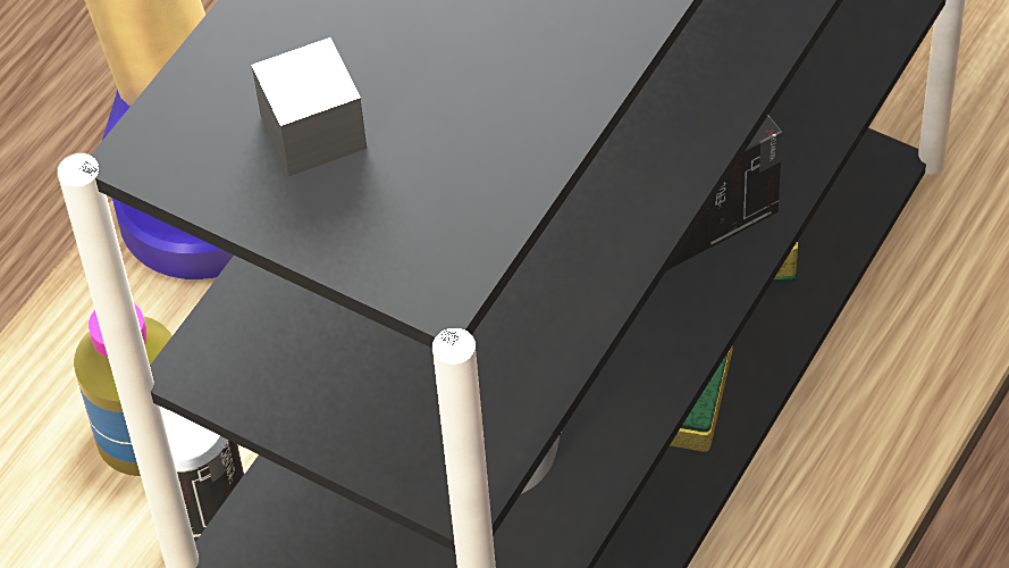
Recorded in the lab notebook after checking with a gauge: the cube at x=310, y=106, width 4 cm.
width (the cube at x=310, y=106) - 4 cm
